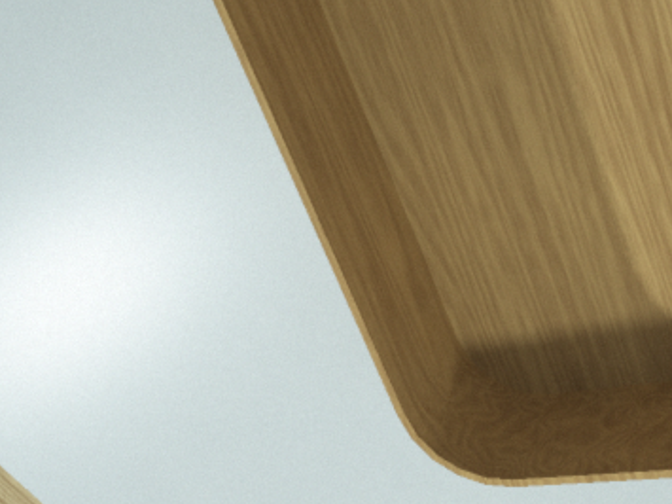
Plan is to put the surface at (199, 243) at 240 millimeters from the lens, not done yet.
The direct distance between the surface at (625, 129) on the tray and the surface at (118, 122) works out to 171 millimeters.
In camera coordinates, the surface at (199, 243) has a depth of 330 millimeters.
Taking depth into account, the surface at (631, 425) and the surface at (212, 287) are 155 millimeters apart.
